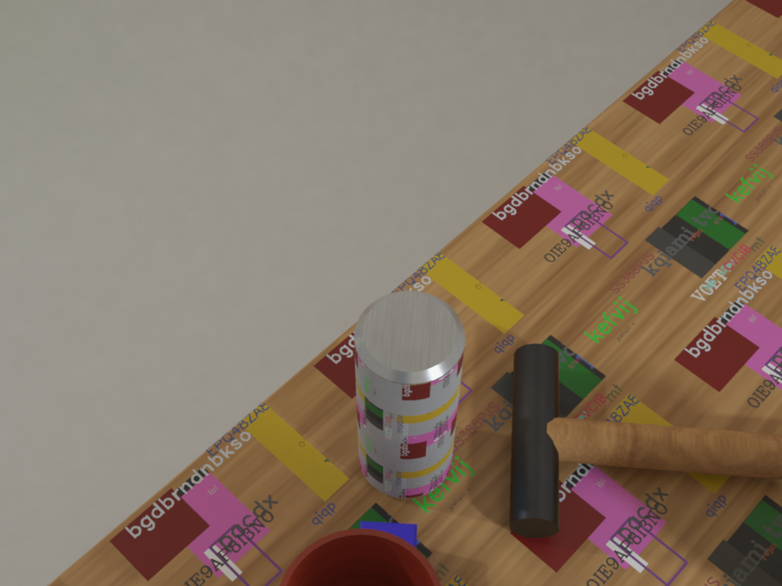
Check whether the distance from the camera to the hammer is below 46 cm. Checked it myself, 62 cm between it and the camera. No
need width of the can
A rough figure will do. About 5 cm
